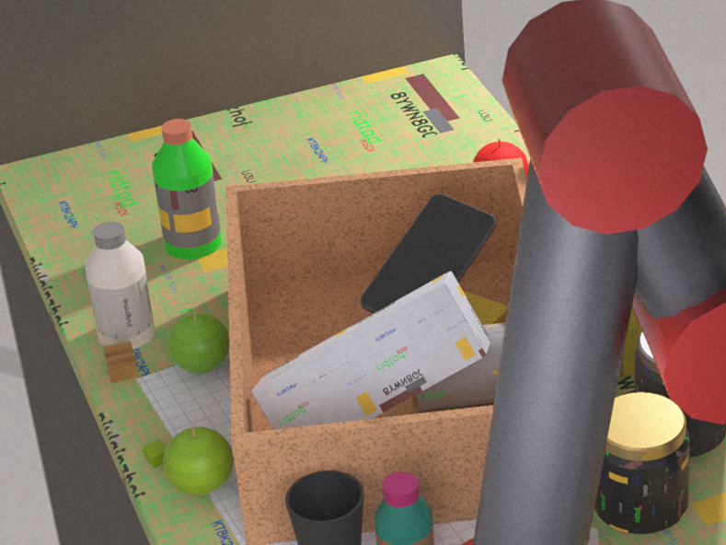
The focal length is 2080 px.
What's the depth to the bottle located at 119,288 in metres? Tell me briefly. Depth: 2.03m.
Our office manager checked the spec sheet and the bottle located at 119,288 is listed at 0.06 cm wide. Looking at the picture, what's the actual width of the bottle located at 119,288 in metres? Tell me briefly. It looks closer to 0.06m, so I'd double-check that 0.06 cm.
